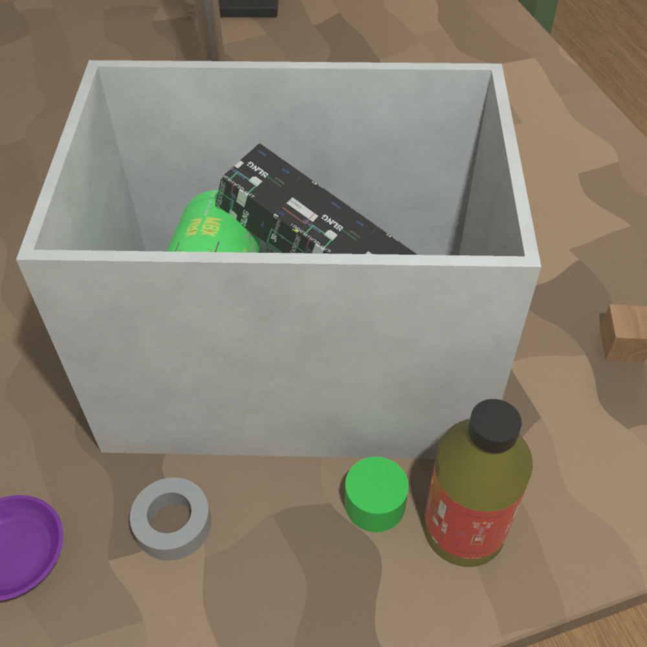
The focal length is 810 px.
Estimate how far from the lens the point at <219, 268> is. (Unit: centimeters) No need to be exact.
46 cm
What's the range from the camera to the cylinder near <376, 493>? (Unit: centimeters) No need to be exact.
58 cm
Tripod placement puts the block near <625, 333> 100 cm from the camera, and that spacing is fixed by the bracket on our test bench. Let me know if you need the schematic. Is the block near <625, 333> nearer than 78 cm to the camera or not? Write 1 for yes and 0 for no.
0
